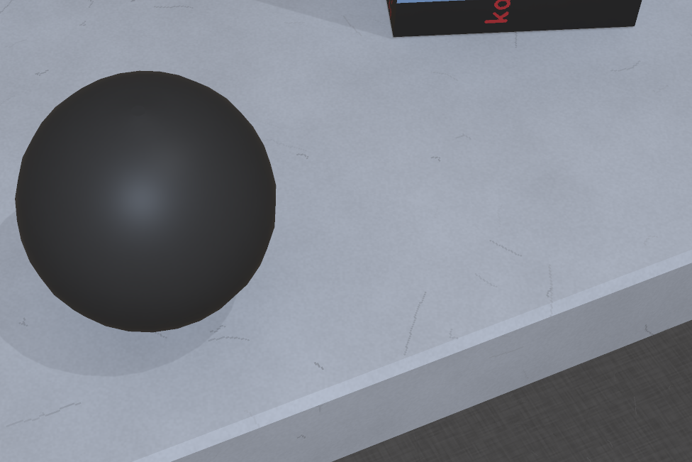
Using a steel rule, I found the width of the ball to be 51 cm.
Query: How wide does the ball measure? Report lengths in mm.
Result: It looks closer to 51 millimeters, so I'd double-check that 51 cm.
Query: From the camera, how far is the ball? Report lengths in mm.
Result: 254 millimeters
